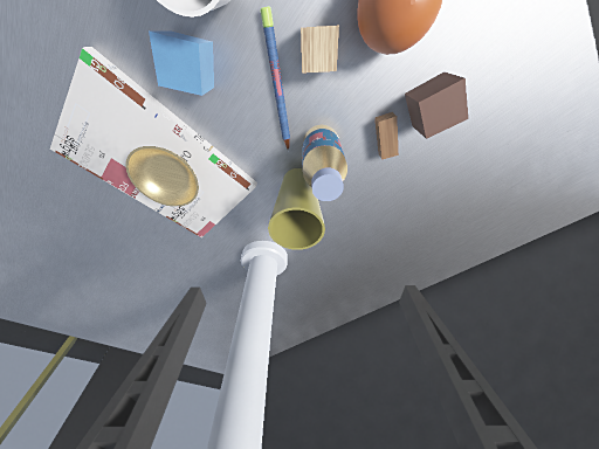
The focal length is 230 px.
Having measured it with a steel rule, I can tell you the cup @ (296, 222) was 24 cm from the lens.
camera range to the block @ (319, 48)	16 cm
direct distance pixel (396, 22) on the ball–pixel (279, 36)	9 cm
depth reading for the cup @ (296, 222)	24 cm
